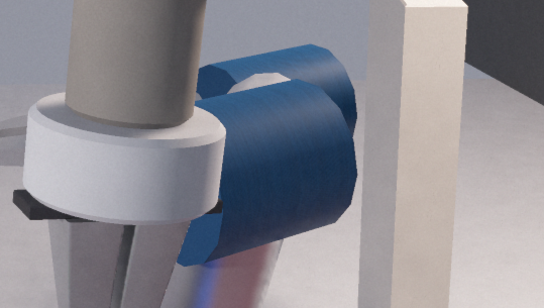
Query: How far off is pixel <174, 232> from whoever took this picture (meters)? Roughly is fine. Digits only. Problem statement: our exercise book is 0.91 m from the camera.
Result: 0.58
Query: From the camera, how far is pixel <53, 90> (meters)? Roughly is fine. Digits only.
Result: 5.19
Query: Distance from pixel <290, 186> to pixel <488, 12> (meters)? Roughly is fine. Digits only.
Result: 4.7
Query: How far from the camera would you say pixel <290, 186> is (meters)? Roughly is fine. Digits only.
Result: 0.82
